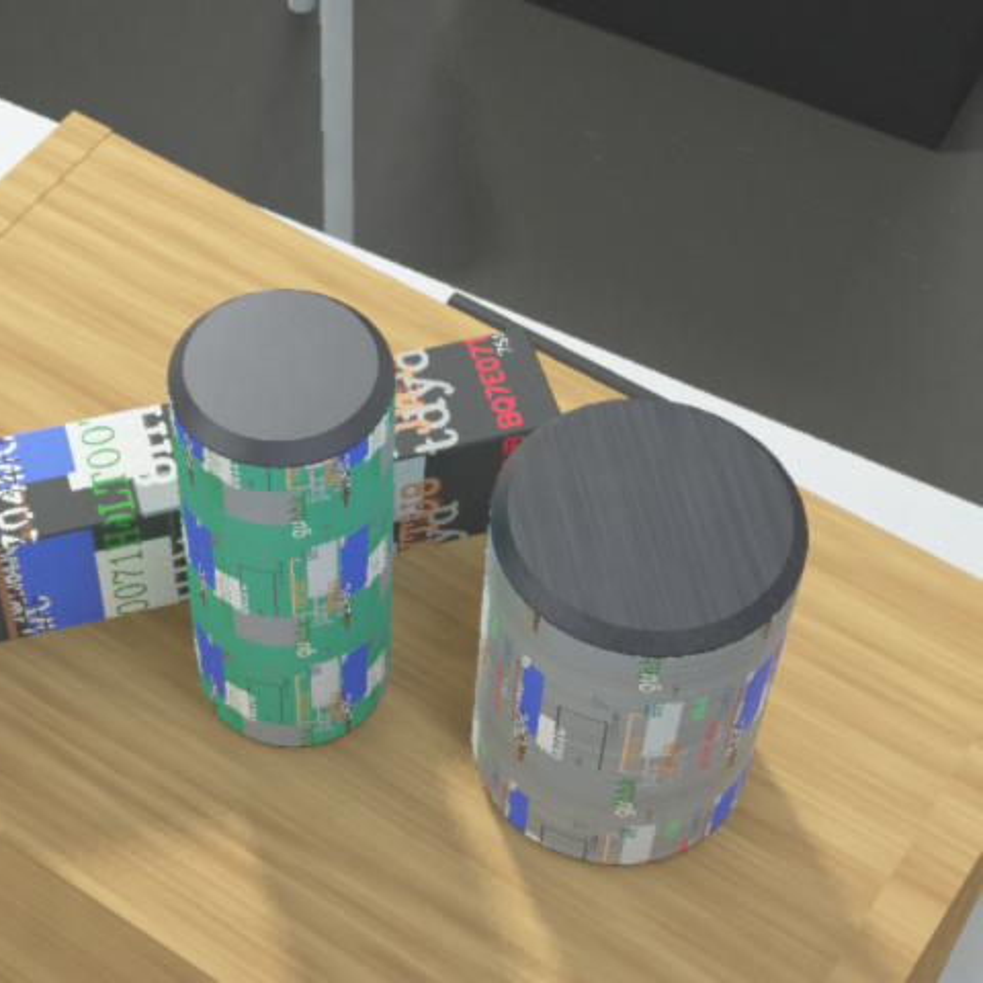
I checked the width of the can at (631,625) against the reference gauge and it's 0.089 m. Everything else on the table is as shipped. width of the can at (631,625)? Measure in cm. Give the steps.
Real size ≈ 8.9 cm (as stated)
There's nothing to calculate: the width is 8.9 cm.
